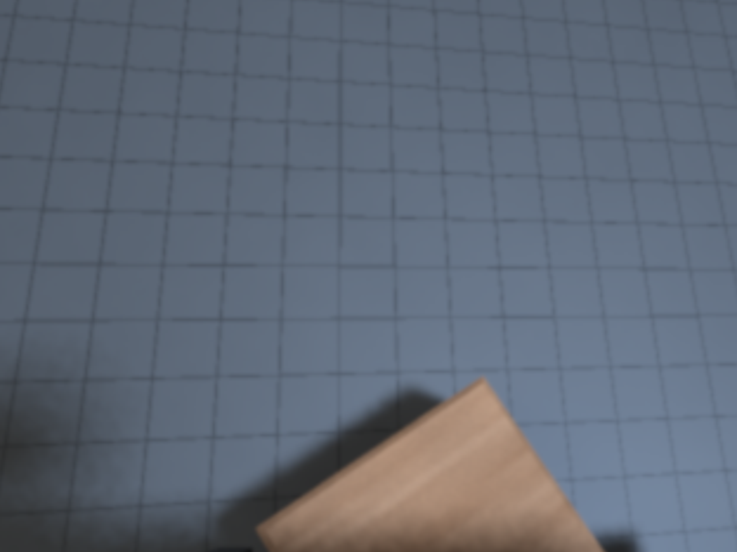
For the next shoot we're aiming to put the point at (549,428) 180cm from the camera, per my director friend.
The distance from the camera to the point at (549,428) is 18cm.
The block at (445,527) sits 14cm from the camera.
